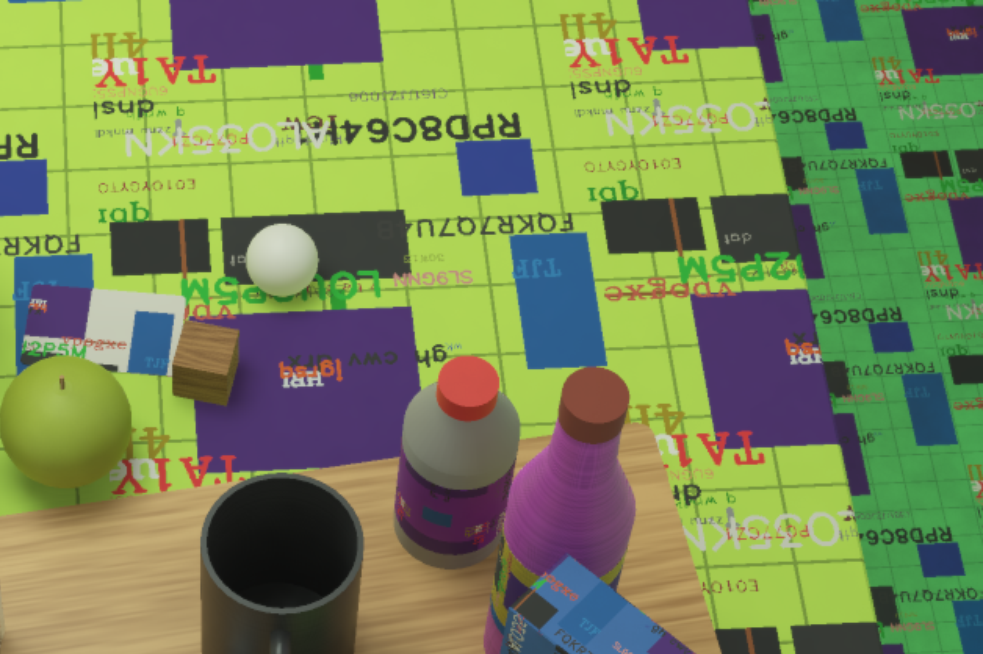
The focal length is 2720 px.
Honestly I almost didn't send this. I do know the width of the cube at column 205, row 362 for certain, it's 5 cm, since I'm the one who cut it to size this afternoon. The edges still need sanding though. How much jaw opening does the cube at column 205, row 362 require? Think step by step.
Physical size ≈ 5.0 cm (your figure)
Answer: 5.0 cm
